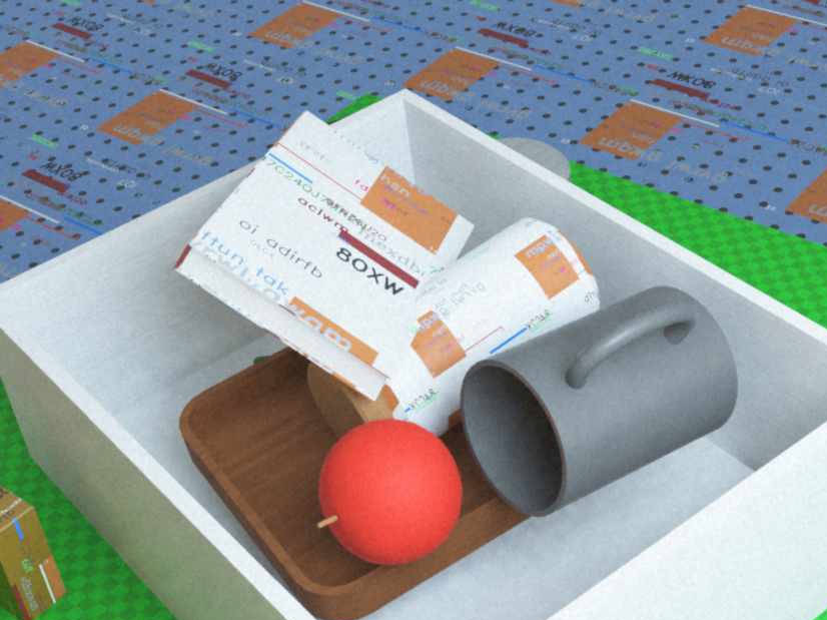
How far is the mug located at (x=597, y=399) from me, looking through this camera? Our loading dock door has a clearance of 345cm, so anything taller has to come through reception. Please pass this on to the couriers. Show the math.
True span ≈ 13.6 cm
Opposite edges: (474, 457), (723, 333)
Apparent span = sqrt((723 - 474)^2 + (457 - 333)^2) = 278 px
Focal length ≈ 1580 px
Depth = focal length * true span / apparent span = 1580 * 13.6 / 278 = 77.3 cm
